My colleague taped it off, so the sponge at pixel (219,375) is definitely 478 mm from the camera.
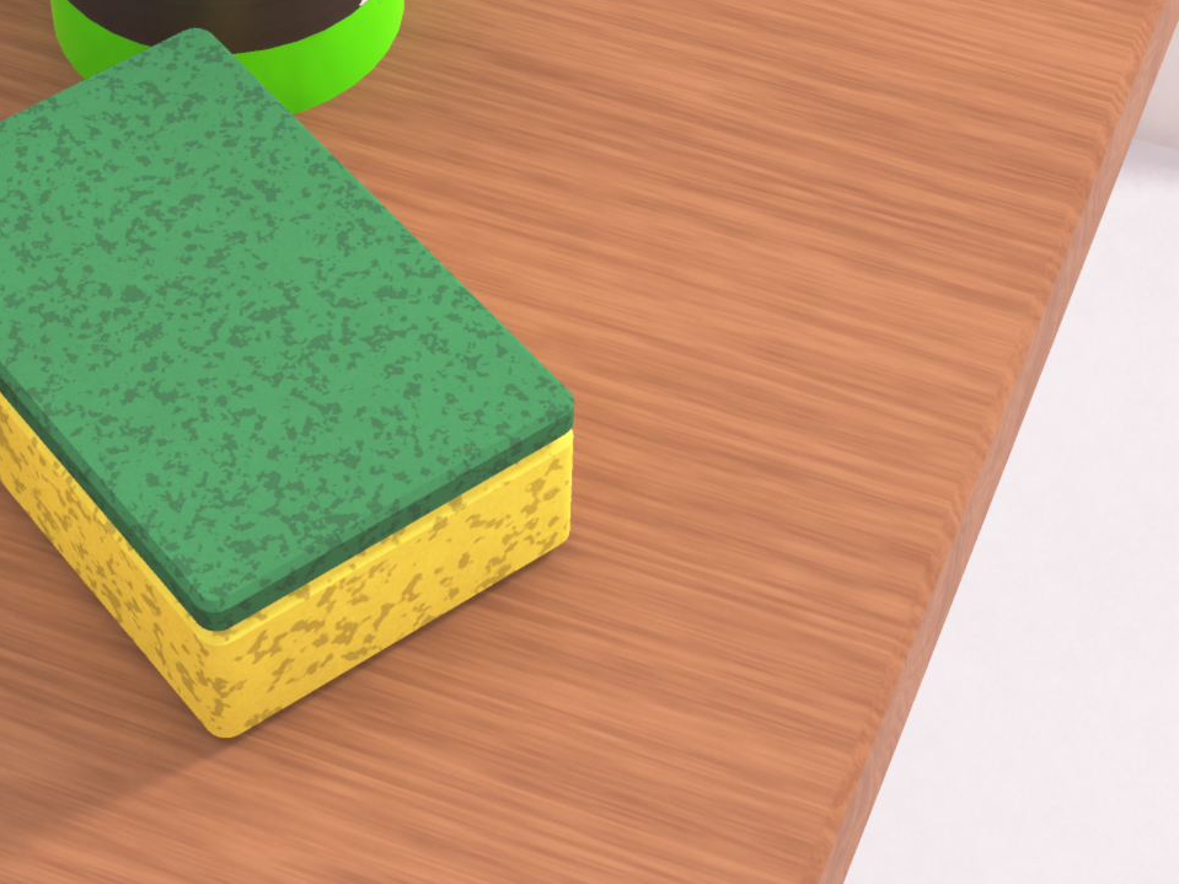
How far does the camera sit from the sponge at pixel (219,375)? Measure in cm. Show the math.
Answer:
Depth = 47.8 cm (given)
Answer: 47.8 cm
